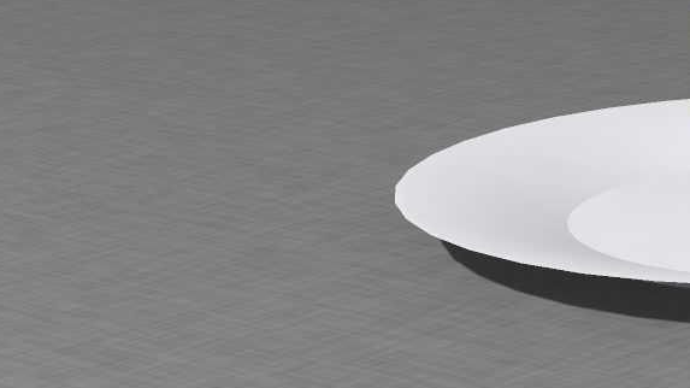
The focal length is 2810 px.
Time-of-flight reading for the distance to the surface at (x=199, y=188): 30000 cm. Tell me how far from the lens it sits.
It looks closer to 99.5 cm, so I'd double-check that 30000 cm.
